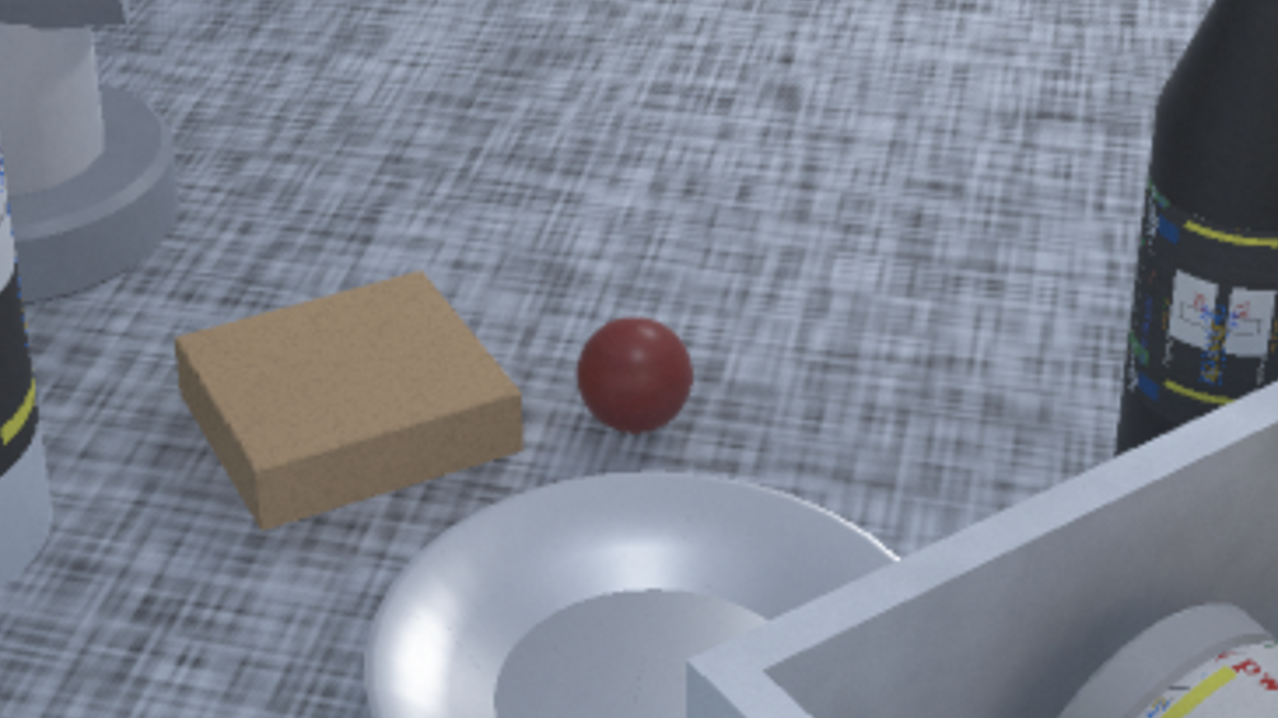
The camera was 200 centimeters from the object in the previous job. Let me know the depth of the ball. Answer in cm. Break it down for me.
Actual span ≈ 3.8 cm
Endpoints: (579, 374), (691, 374)
Span in pixels = 691 − 579 = 112 px
Focal length ≈ 2370 px
Depth = focal length × actual span / span in pixels = 2370 × 3.8 / 112 = 80.4 cm
